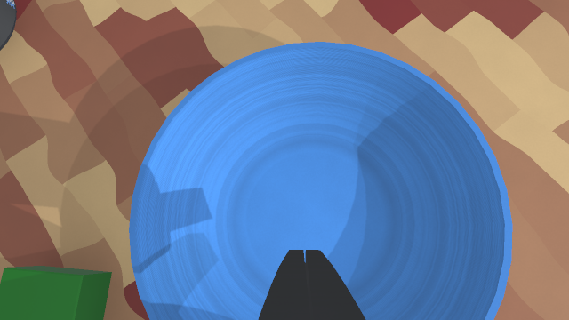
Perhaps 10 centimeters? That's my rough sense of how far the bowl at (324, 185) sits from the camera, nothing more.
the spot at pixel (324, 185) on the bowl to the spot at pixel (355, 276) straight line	4.9 centimeters.
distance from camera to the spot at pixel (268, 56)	18.3 centimeters.
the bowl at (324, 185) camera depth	19.7 centimeters.
